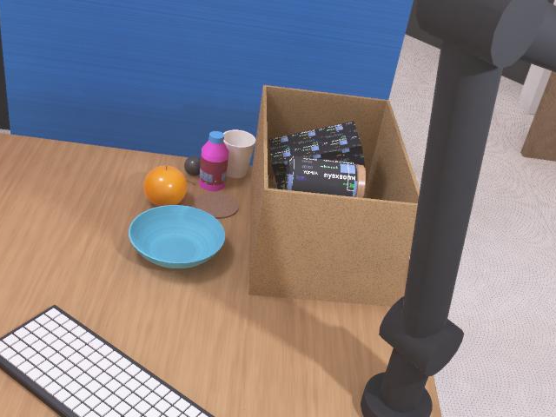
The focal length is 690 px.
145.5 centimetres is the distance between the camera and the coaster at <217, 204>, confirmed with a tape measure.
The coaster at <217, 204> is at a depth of 145.5 centimetres.
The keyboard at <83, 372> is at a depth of 103.9 centimetres.
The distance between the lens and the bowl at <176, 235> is 135 centimetres.
